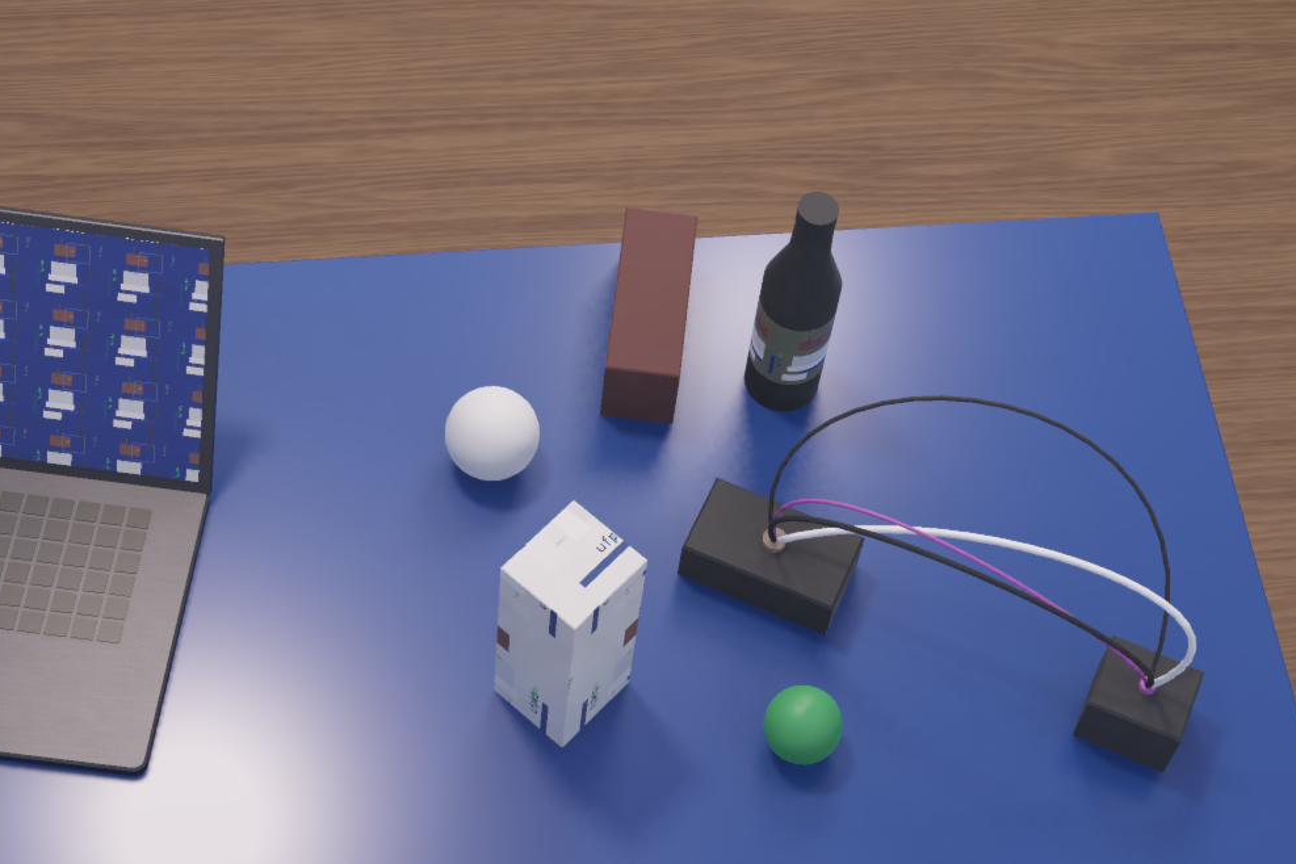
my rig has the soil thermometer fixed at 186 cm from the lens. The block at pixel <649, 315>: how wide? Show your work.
Distance from the camera ≈ 199.3 cm
Edges: (613, 311), (686, 320)
Apparent size = √((686 − 613)² + (320 − 311)²) = 74 px
Focal length ≈ 2580 px
True size = distance from the camera × apparent size / focal length = 199.3 × 74 / 2580 = 5.7 cm
